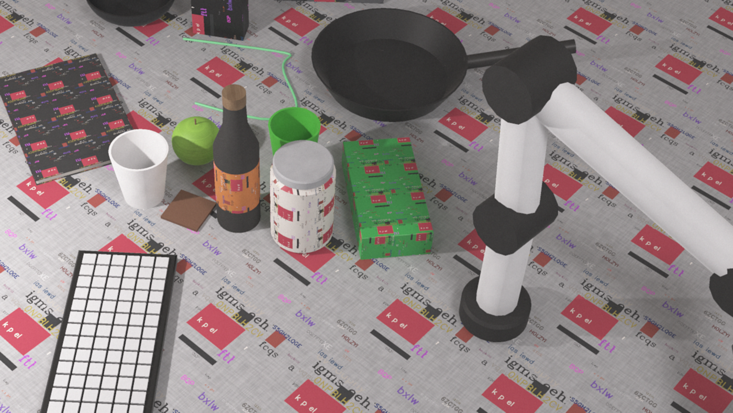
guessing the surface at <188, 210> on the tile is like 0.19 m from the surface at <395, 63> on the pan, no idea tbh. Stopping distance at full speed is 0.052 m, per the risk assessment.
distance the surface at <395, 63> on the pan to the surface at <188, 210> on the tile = 0.44 m
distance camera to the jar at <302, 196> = 1.5 m
